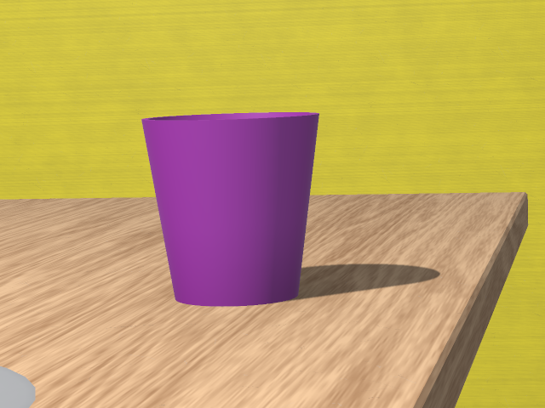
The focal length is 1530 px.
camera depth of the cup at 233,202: 712 mm
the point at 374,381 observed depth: 546 mm
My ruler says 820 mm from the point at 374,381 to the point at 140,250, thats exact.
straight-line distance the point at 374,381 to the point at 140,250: 820 mm
